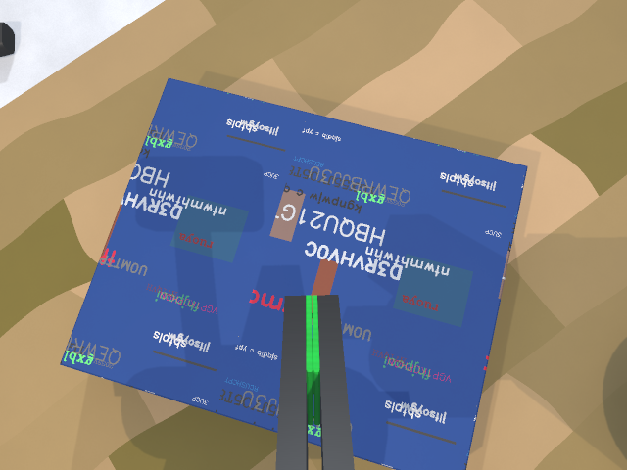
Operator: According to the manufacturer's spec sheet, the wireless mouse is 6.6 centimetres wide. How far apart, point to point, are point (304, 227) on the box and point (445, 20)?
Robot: 16 centimetres
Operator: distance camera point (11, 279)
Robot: 25.7 centimetres
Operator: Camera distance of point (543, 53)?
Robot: 27.4 centimetres
